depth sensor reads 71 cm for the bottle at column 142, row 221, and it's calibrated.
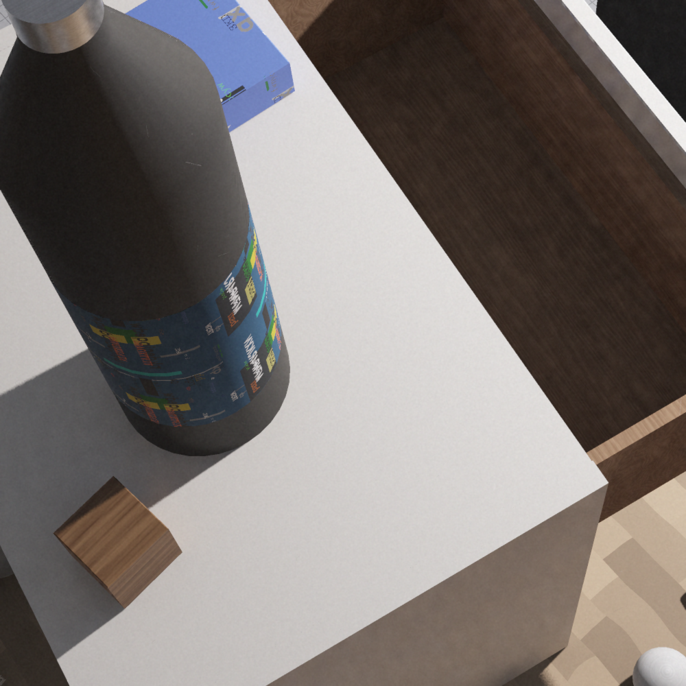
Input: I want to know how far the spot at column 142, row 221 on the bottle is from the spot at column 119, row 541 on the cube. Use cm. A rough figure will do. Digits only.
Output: 27
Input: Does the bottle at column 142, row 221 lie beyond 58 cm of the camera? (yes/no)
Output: Yes
